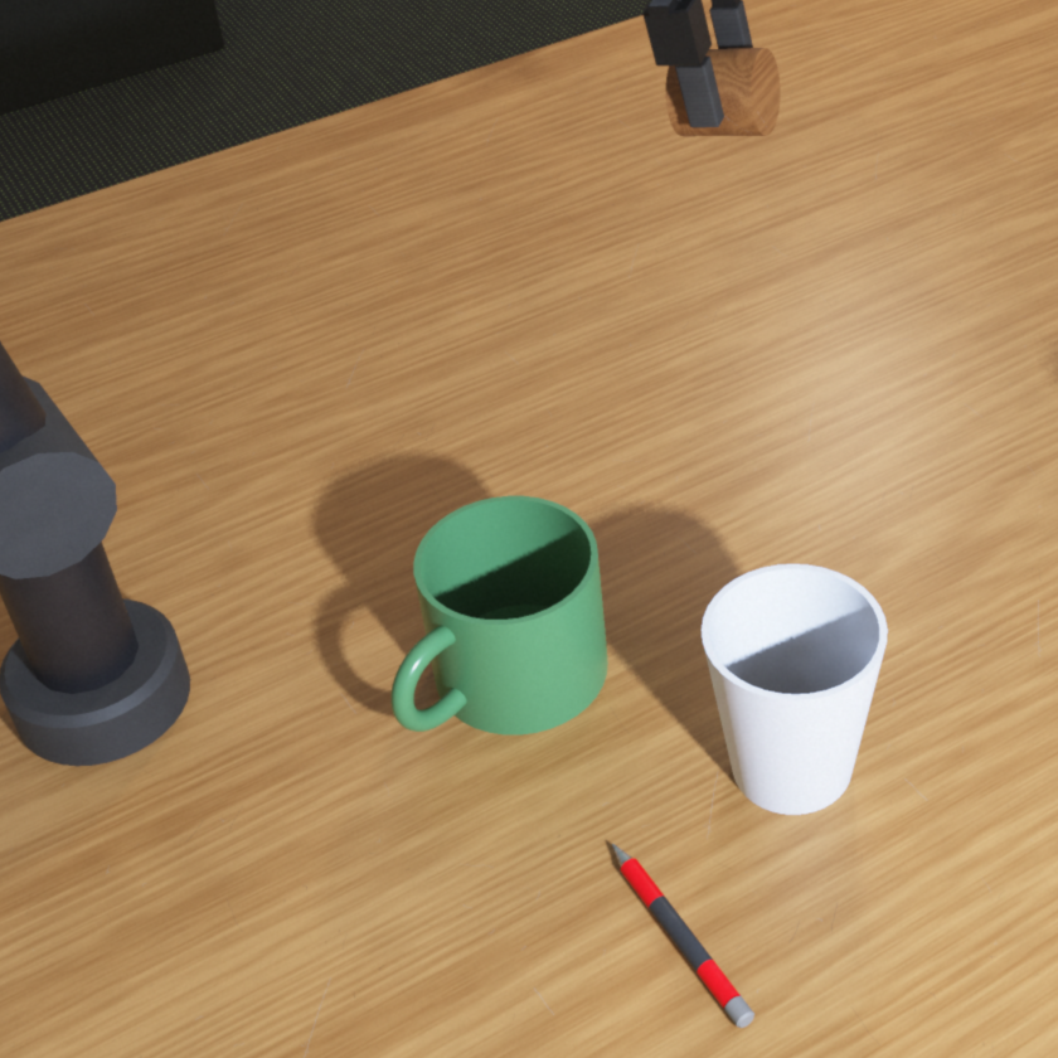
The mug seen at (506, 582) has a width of 0.083 m.
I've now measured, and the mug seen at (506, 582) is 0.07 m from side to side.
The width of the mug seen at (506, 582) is 0.07 m.
